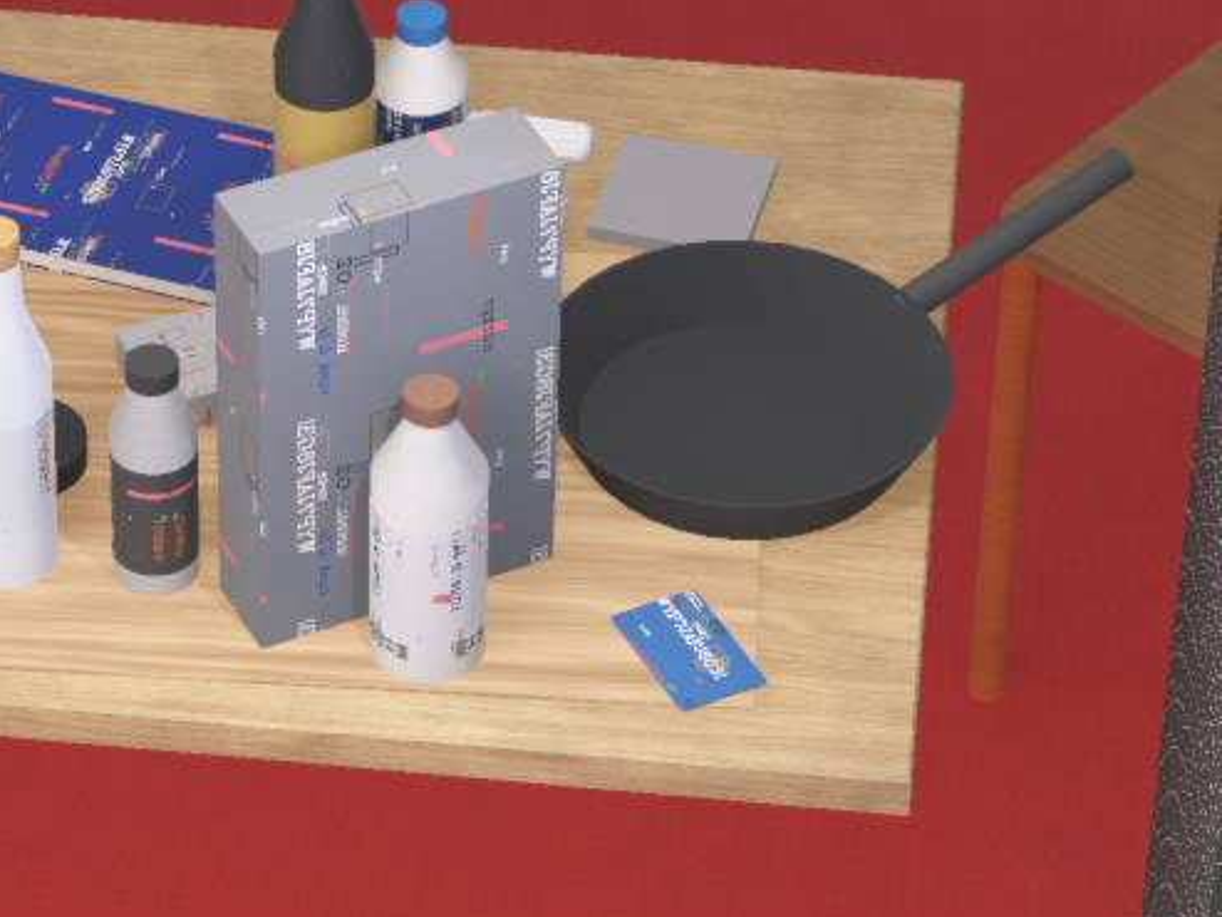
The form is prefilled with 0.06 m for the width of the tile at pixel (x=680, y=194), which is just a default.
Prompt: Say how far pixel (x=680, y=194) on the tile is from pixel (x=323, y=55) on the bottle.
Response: Around 0.26 m.

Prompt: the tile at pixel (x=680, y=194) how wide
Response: Around 0.09 m.

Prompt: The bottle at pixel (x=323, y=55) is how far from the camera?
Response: Around 3.63 m.

